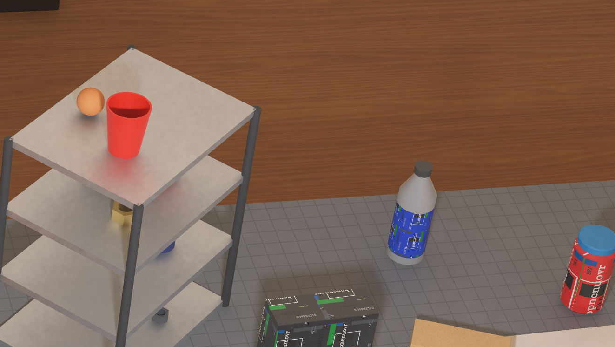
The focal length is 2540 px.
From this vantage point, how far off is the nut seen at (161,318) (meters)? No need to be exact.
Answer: 4.1 m
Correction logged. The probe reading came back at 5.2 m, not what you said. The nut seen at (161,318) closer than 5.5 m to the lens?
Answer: Yep
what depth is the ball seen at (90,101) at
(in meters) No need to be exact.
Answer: 4.9 m
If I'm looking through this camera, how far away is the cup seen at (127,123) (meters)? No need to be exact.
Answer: 4.7 m
